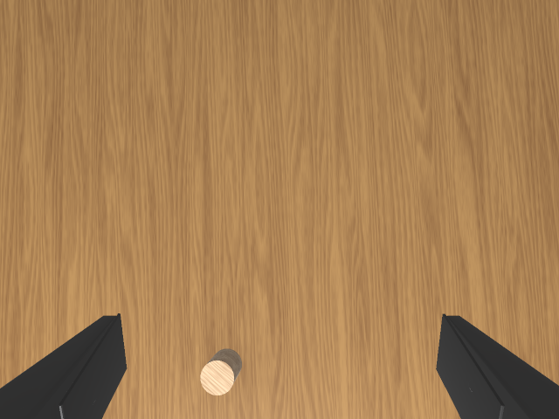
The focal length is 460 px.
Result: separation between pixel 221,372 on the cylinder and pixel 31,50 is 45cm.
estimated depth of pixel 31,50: 57cm
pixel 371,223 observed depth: 53cm
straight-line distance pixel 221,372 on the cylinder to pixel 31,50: 45cm
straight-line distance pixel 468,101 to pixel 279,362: 37cm
